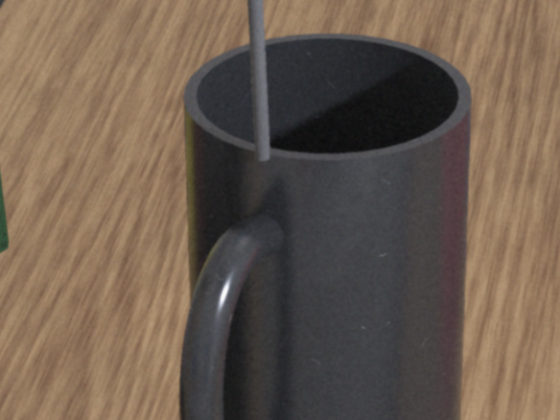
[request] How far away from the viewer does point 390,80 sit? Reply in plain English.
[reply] Close to 59.6 centimeters.
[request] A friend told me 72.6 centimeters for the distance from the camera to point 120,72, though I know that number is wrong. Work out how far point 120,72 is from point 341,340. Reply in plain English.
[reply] Around 63.2 centimeters, point to point.
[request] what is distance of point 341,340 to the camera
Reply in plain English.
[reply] Somewhere near 56.2 centimeters.
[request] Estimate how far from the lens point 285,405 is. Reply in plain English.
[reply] Roughly 57.2 centimeters.
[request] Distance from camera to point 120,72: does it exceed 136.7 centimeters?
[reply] No.
